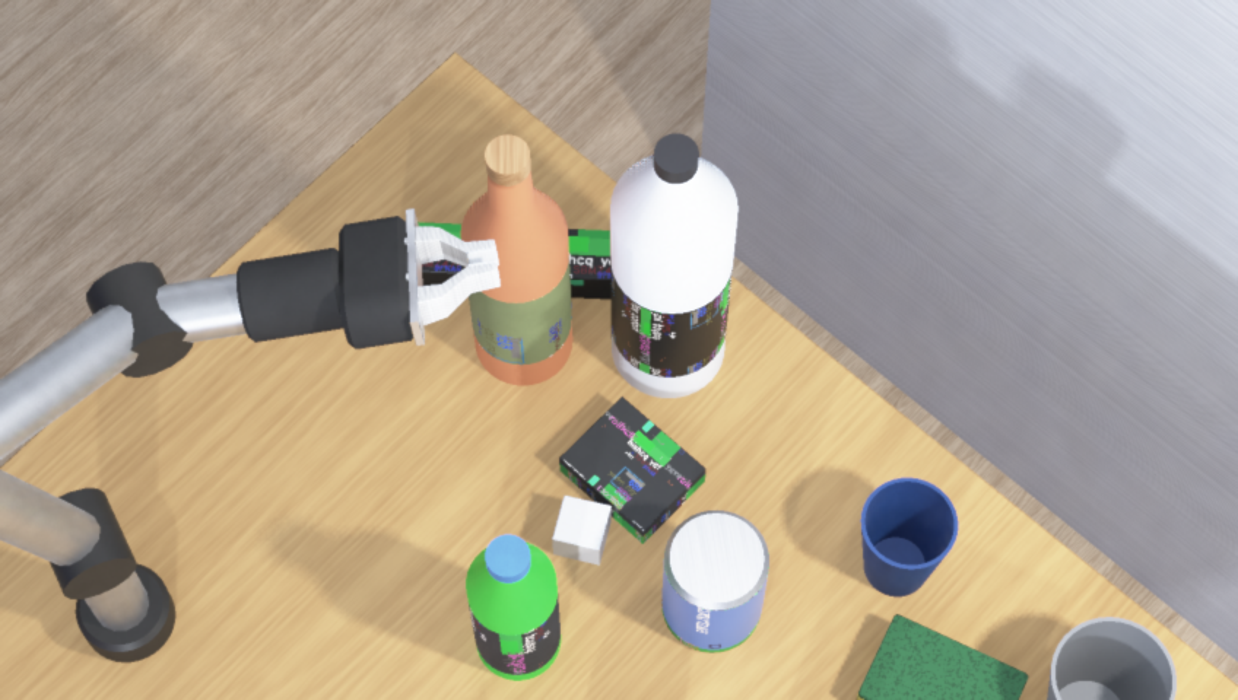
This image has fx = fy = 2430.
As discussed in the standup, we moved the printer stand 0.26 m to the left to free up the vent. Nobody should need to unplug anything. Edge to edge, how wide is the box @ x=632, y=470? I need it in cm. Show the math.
Distance from the camera ~ 181.3 cm
Opposite edges: (588, 430), (676, 508)
Apparent size = sqrt((676 - 588)**2 + (508 - 430)**2) = 118 px
Real size = distance from the camera * apparent size / focal length = 181.3 * 118 / 2430 = 8.8 cm
